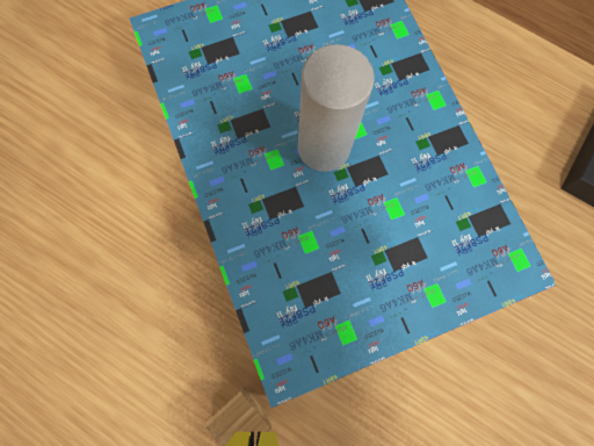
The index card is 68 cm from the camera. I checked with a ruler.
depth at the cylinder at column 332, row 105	19 cm
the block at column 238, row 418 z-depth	23 cm
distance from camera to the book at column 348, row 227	25 cm
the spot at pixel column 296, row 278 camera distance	24 cm
